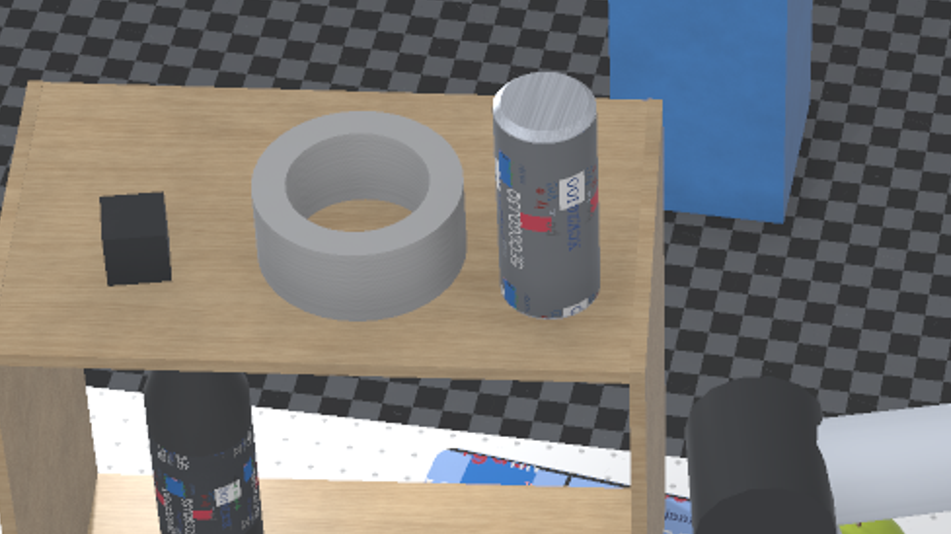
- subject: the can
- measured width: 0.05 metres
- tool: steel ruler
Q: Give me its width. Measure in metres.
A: 0.05 metres
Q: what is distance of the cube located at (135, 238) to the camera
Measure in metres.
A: 2.37 metres
